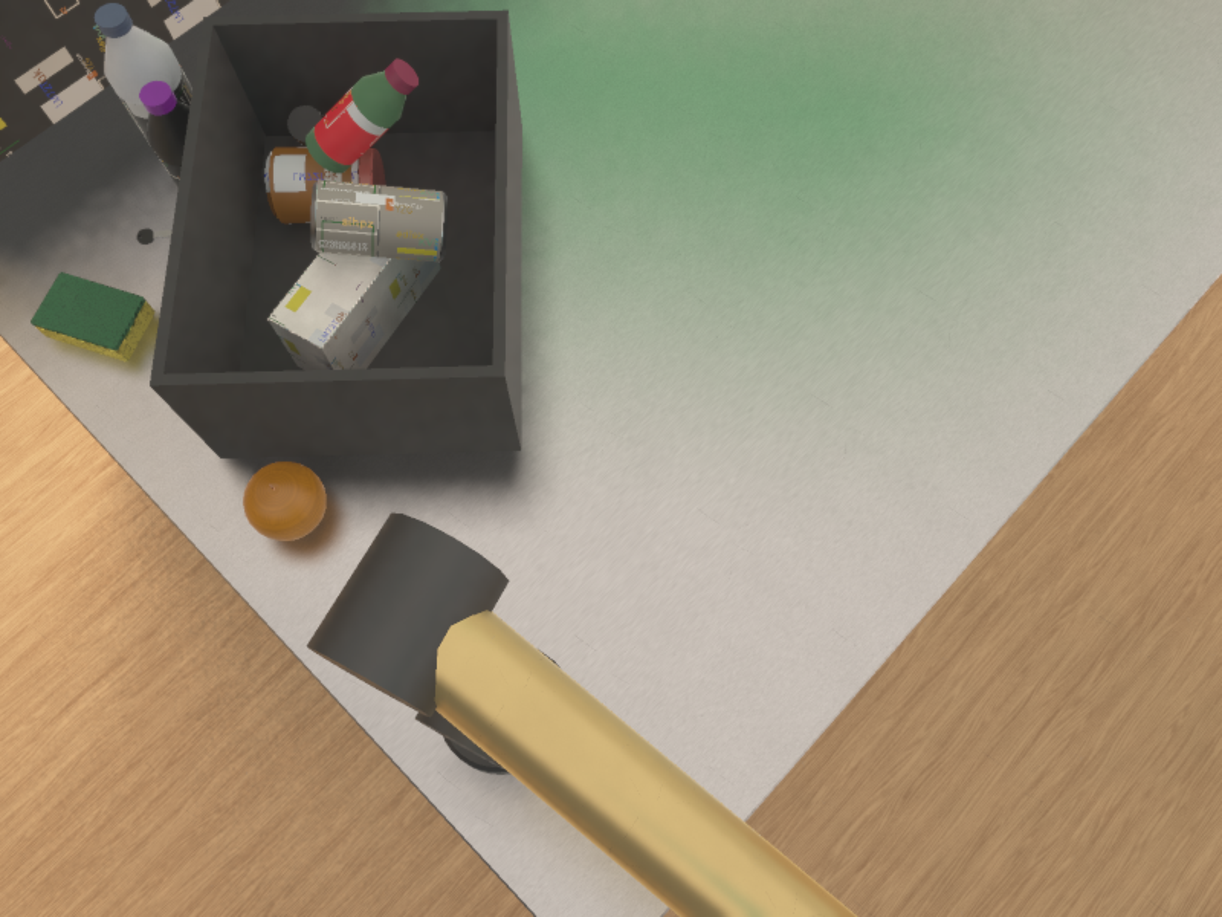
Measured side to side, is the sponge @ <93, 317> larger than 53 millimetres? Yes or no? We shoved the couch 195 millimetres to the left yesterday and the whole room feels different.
yes

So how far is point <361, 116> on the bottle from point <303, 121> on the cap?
117 millimetres

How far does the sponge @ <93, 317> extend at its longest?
105 millimetres

